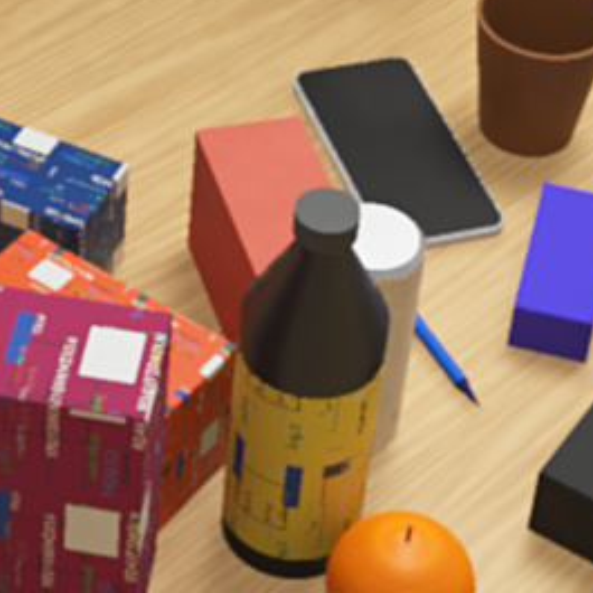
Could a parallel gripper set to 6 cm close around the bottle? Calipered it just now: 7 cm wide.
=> No
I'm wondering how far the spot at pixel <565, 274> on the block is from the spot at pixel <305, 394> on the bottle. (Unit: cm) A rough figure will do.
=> It comes to 28 cm.
